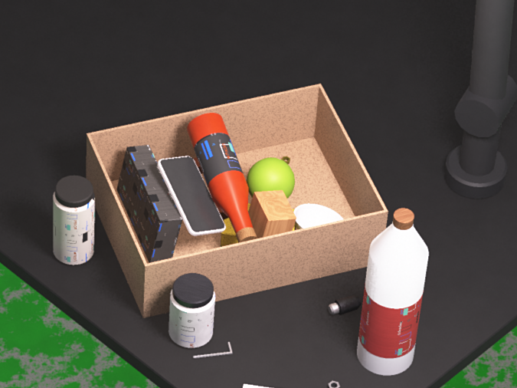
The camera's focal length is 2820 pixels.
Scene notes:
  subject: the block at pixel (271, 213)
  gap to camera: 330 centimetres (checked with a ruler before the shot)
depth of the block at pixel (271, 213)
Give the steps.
Distance ≈ 330.0 cm (your figure)
So the depth is 330.0 cm.
